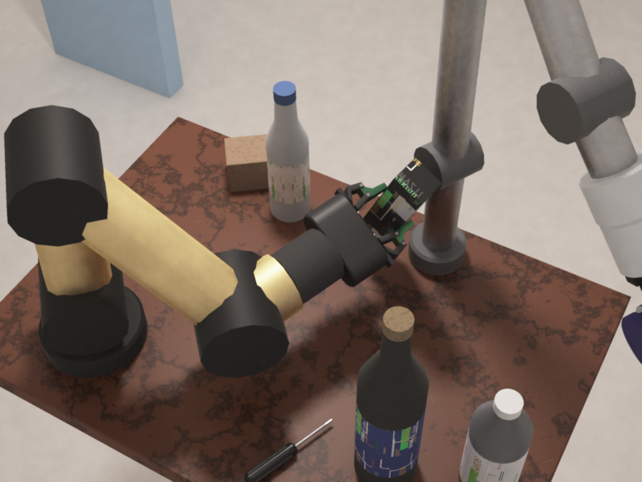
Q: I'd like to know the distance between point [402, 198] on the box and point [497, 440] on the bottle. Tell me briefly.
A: Somewhere around 30.8 centimetres.
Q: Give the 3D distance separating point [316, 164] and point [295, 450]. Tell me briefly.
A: Estimated: 170 centimetres.
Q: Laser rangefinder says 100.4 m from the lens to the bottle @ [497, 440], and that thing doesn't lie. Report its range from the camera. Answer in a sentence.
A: It looks closer to 100.4 centimetres, so I'd double-check that 100.4 m.
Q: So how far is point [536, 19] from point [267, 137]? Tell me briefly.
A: About 51.2 centimetres, straight-line.
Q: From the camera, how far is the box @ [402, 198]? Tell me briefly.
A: Roughly 113.9 centimetres.
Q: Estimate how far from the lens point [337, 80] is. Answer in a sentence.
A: I'd estimate 300.9 centimetres.
